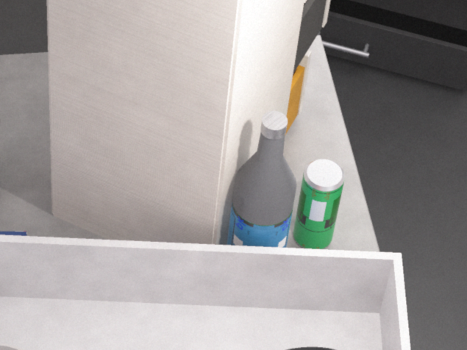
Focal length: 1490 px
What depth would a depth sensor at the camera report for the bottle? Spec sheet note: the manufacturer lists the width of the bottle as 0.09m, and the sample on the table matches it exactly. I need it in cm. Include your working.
True size ≈ 9.0 cm (as stated)
Edges: (235, 176), (295, 183)
Apparent size = sqrt((295 - 235)^2 + (183 - 176)^2) = 60 px
Distance from the camera = focal length * true size / apparent size = 1490 * 9.0 / 60 = 223.5 cm
